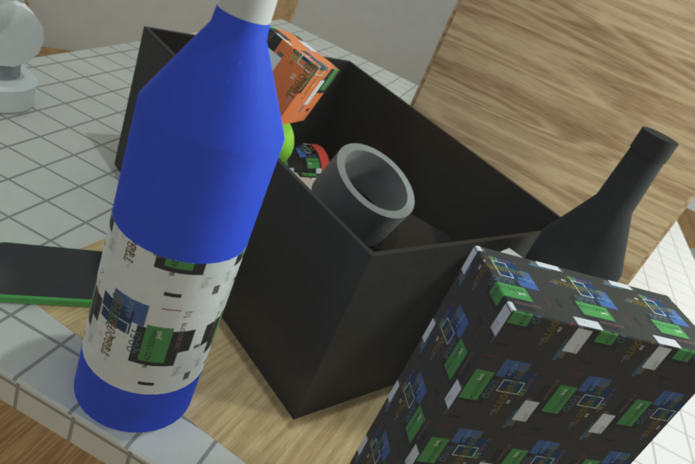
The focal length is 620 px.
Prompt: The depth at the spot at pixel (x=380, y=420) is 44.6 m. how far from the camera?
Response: I think there's been a mix-up: it looks like 44.6 cm, not 44.6 m.

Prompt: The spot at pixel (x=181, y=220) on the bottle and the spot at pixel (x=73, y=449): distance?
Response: 105.2 cm.

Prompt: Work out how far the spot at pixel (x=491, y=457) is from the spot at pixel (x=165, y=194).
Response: 26.2 cm.

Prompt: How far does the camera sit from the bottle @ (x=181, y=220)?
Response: 35.2 cm.

